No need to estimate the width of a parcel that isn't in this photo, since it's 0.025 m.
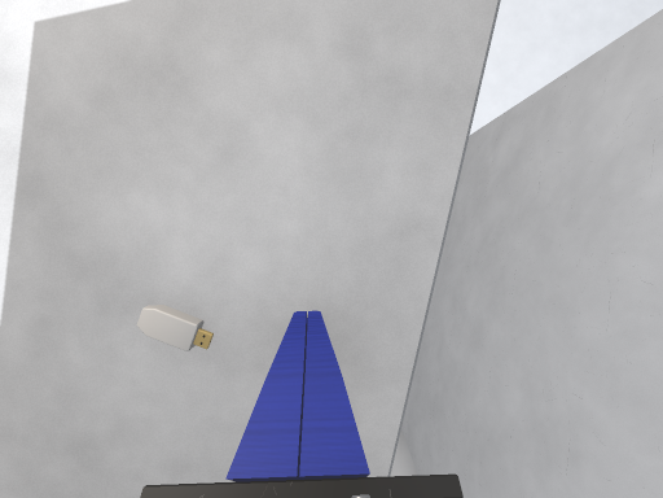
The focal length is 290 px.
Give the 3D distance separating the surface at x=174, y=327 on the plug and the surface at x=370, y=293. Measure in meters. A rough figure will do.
0.09 m

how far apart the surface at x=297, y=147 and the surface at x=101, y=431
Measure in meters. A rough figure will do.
0.17 m

